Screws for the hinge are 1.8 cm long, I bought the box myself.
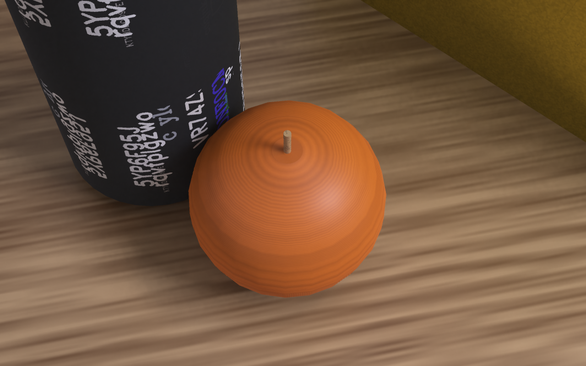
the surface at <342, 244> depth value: 27.8 cm.
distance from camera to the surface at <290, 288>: 28.7 cm.
